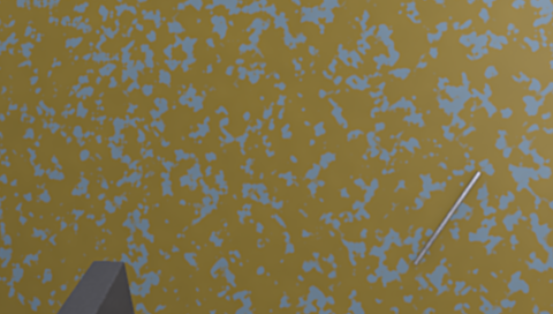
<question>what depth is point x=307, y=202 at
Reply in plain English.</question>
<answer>It's about 427 millimeters away.</answer>
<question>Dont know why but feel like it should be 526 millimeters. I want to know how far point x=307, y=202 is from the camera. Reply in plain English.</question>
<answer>Looks like 427 millimeters.</answer>
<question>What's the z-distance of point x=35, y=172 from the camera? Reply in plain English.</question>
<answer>Around 497 millimeters.</answer>
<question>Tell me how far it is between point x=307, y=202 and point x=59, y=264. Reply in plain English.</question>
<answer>approx 209 millimeters</answer>
